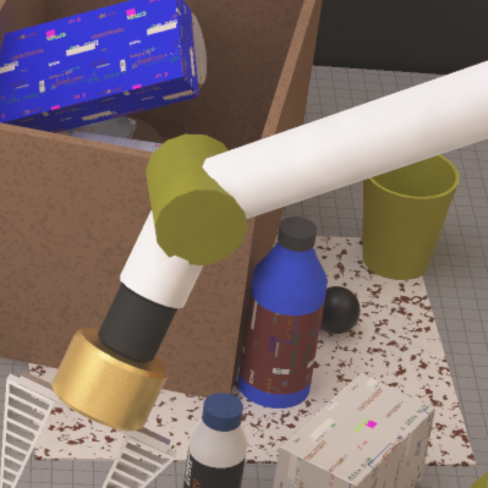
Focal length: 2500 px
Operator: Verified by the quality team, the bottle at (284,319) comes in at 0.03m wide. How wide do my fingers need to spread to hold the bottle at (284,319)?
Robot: 0.03m
